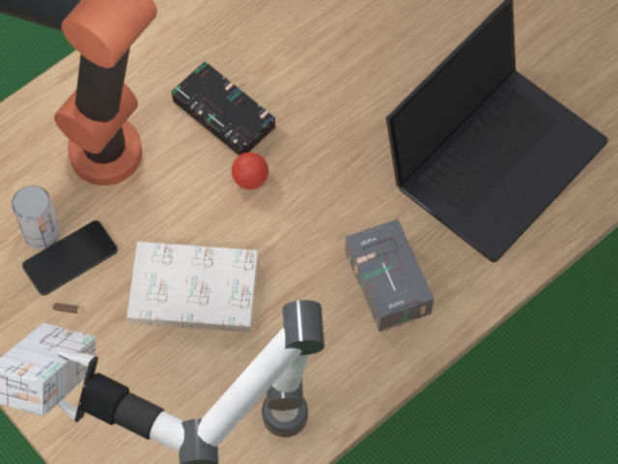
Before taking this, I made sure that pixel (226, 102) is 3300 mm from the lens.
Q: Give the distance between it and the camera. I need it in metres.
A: 3.3 meters
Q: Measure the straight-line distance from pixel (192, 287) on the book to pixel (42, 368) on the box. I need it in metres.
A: 0.49 meters
